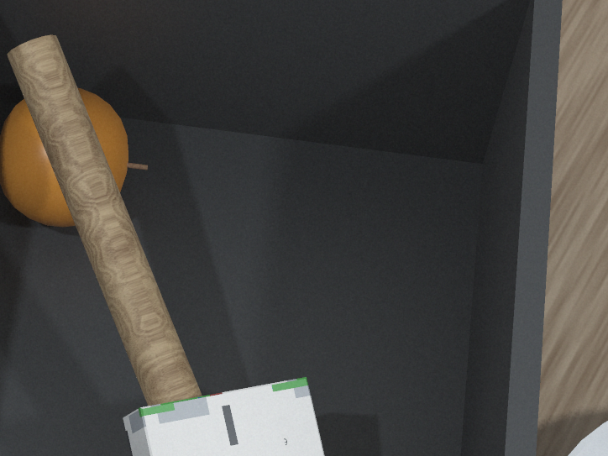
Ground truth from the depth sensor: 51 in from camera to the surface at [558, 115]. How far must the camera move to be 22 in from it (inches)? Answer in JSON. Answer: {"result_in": 29}
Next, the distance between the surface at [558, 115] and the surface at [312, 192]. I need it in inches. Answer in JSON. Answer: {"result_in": 5.9}
